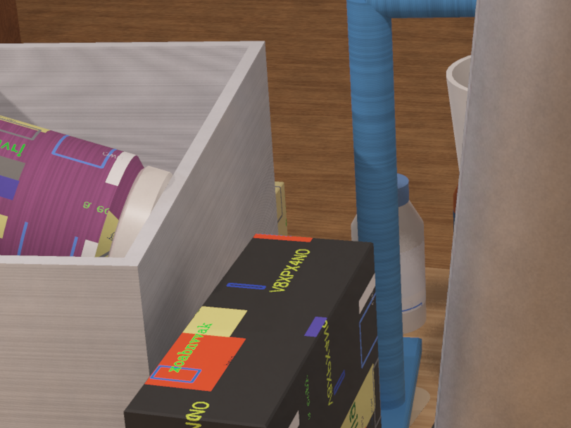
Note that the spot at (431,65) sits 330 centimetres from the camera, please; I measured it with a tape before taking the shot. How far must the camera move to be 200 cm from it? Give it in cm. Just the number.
130
